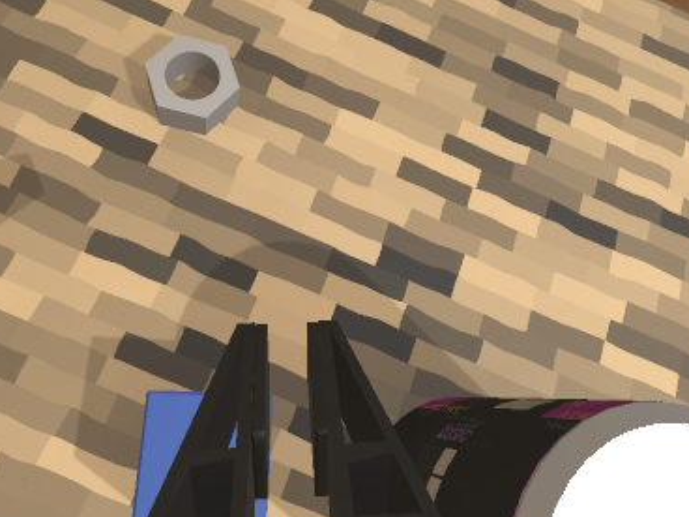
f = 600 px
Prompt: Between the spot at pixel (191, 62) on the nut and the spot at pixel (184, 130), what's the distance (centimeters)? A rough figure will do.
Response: 3 cm.

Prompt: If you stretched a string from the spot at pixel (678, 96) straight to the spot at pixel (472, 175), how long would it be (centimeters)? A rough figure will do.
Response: 12 cm.

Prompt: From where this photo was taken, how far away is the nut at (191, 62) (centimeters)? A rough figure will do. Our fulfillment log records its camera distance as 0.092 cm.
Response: That 0.092 cm doesn't fit this picture. I'd estimate 23 cm.

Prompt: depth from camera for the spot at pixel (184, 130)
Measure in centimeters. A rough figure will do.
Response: 23 cm.

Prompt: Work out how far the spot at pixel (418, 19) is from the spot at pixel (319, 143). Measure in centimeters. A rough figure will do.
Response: 8 cm.

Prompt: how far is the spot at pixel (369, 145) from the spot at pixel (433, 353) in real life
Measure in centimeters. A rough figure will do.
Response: 9 cm.

